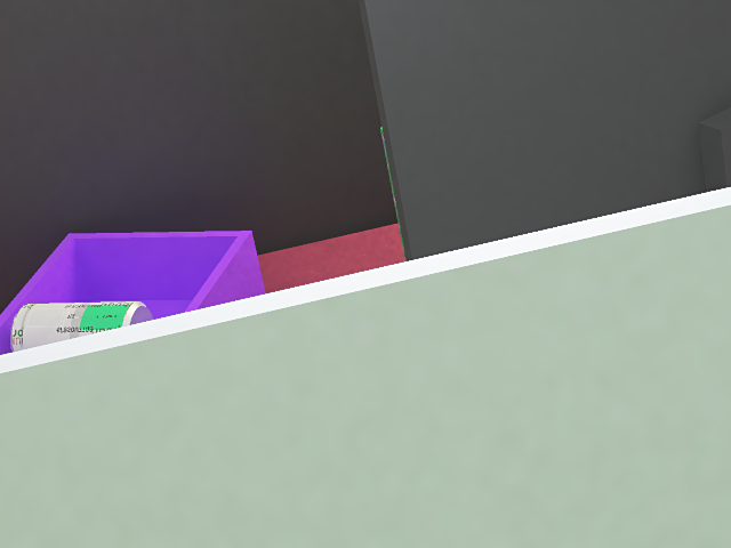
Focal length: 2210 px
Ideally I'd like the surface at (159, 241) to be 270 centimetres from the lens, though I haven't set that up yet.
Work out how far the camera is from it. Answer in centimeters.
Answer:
220.1 cm
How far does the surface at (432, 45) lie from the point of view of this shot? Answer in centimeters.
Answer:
156 cm
